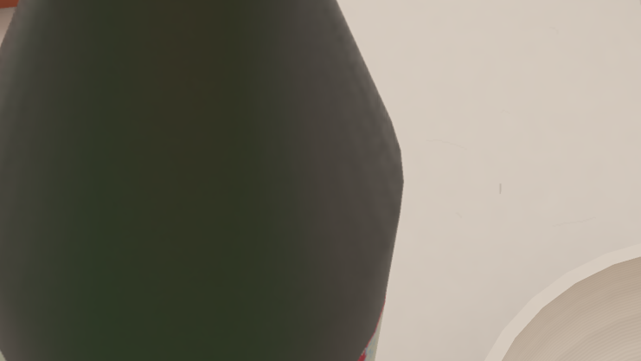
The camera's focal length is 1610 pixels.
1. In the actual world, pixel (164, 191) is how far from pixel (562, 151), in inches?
8.8
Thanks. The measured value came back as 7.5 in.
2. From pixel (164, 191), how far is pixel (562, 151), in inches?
7.5
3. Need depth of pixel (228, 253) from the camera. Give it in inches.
6.4
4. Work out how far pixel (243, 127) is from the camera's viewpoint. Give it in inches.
6.1
